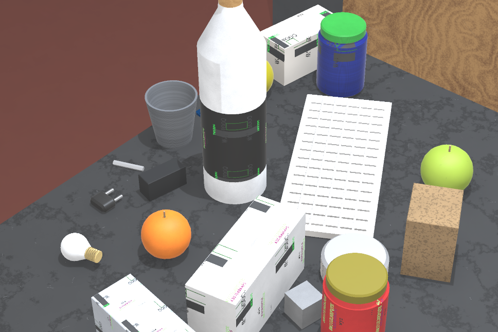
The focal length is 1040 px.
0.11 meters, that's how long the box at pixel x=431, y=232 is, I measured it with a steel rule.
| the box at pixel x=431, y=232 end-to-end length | 0.11 meters |
